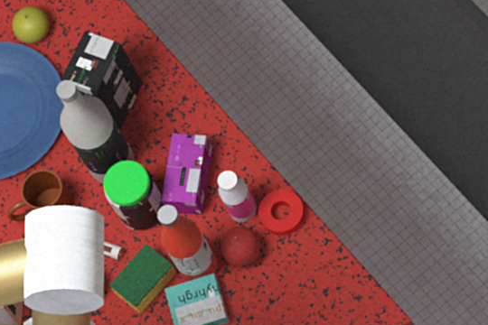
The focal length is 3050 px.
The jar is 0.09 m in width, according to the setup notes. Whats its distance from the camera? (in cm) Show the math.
Physical size ≈ 9.0 cm, as given
Endpoints: (114, 208), (154, 182)
Apparent size = √((154 - 114)² + (208 - 182)²) = 48 px
Depth = focal length · physical size / apparent size = 3050 · 9.0 / 48 = 571.9 cm
